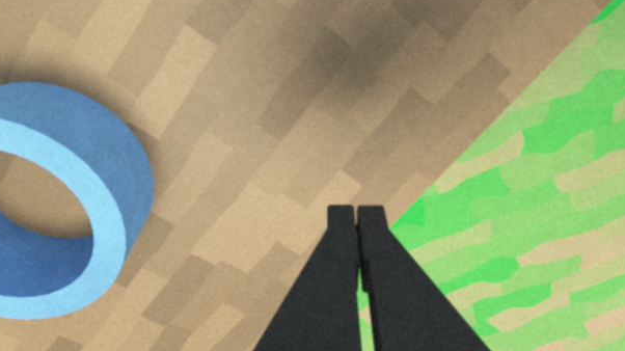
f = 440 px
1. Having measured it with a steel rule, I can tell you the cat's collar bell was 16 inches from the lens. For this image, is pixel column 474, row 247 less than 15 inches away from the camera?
yes
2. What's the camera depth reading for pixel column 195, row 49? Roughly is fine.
8 inches
